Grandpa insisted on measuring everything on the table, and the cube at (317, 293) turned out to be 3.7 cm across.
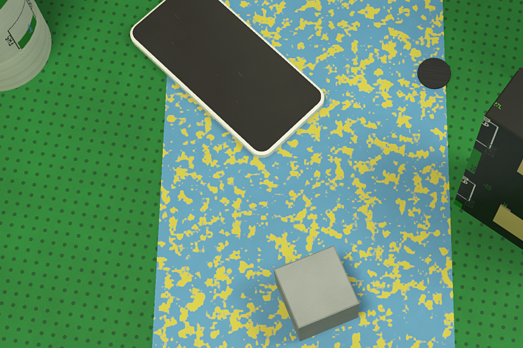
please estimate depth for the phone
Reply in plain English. The phone is at a depth of 62.4 cm.
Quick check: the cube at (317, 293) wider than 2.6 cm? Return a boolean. True
